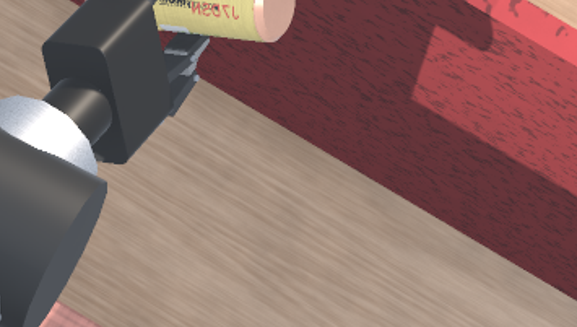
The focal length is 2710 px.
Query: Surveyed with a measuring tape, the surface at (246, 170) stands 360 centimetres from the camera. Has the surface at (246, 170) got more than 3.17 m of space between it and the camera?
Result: yes
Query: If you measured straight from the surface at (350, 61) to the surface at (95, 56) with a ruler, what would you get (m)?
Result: 0.68 m
